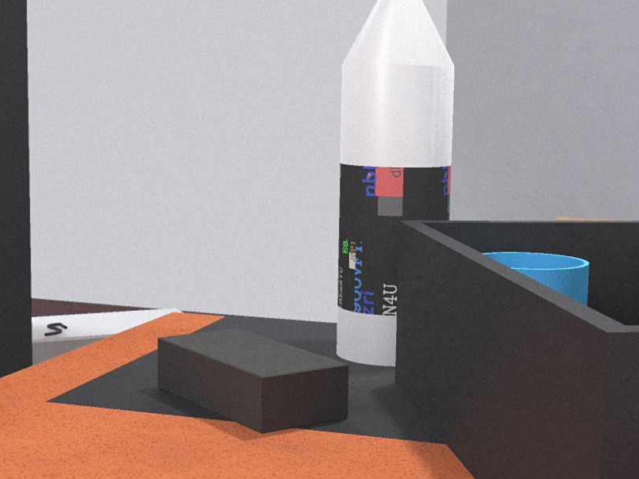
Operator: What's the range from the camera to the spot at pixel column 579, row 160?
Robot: 497.7 centimetres
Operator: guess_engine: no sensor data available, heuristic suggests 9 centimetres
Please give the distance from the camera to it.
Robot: 497.7 centimetres
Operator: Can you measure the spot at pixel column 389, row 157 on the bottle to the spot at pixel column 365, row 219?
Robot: 5.2 centimetres
